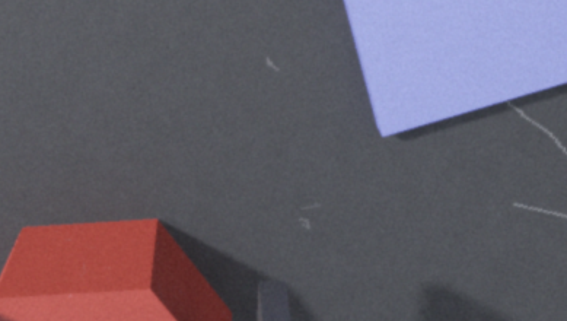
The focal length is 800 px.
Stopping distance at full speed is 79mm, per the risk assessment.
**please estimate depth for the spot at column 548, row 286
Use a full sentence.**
The camera is separated from the spot at column 548, row 286 by 144mm.

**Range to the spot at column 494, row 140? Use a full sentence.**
The depth of the spot at column 494, row 140 is 131mm.

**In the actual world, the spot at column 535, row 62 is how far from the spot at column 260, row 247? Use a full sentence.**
Going straight from the spot at column 535, row 62 to the spot at column 260, row 247 covers 52mm.

